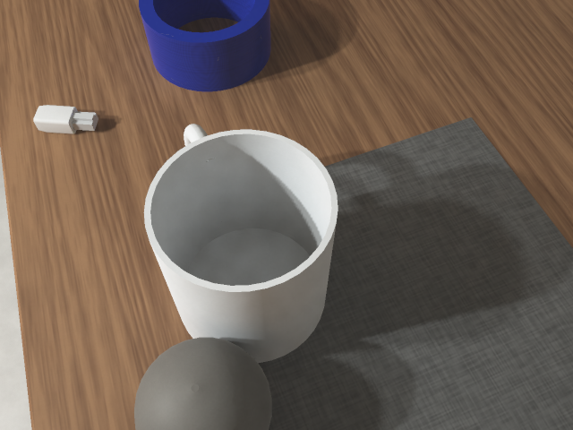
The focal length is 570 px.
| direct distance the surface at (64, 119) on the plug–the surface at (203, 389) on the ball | 24.4 centimeters |
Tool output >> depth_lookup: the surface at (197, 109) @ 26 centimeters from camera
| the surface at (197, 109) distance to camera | 26 centimeters |
